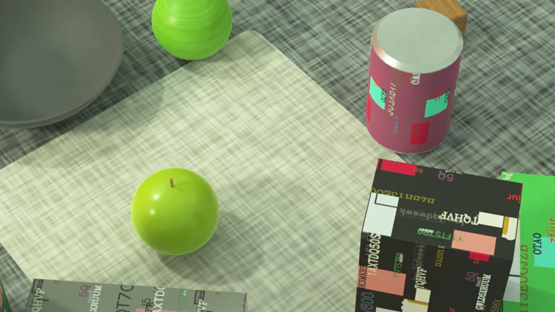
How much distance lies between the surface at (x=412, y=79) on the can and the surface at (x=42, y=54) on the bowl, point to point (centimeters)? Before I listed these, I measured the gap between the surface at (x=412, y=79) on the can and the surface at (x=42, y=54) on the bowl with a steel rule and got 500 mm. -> 50 centimeters
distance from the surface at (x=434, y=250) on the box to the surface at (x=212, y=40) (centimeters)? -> 50 centimeters
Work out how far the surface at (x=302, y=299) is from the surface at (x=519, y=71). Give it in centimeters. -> 44.1 centimeters
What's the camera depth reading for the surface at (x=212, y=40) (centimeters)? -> 142.8 centimeters
